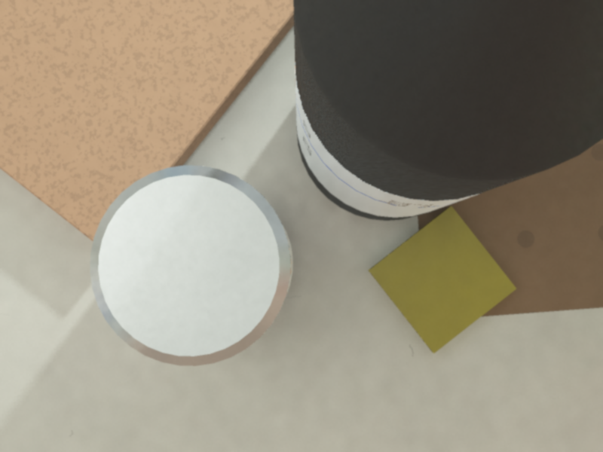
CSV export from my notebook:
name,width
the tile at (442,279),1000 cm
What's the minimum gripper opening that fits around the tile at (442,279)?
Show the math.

1000 cm can't be right, so I'll go by the picture.
Distance from the camera ≈ 43.3 cm
Edge pixels: (401, 311), (483, 247)
Apparent span = sqrt((483 - 401)^2 + (311 - 247)^2) = 104 px
Focal length ≈ 910 px
Real span = distance from the camera * apparent span / focal length = 43.3 * 104 / 910 = 4.9 cm
